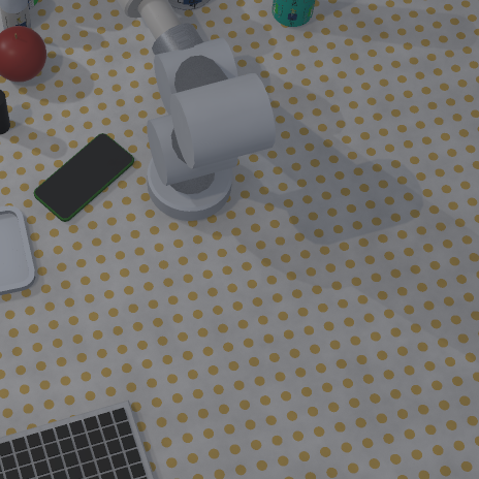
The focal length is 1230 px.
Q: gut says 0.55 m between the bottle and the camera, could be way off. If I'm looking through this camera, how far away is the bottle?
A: The depth is 1.82 m.
